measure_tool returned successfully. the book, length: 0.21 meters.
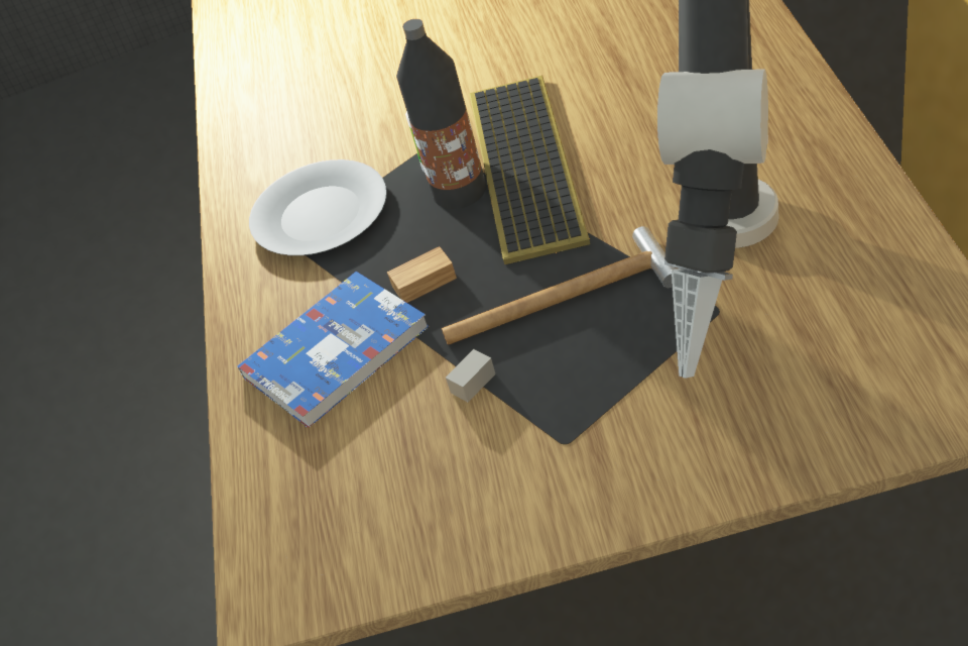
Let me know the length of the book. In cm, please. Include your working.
Actual size = 21.0 cm (your figure)
No estimate is needed, so the answer is 21.0 cm.
